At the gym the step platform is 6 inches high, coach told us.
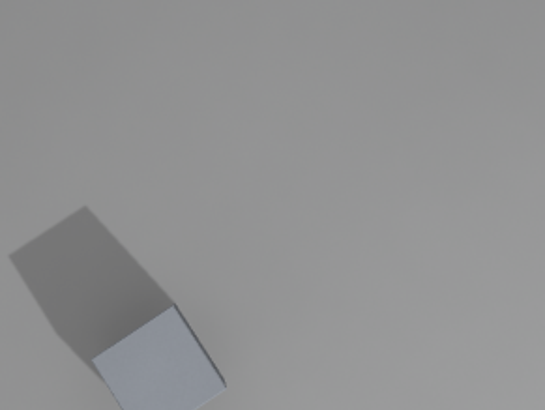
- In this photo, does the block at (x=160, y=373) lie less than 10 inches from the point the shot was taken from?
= Yes.
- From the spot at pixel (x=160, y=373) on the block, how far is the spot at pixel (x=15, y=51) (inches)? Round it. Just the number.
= 4
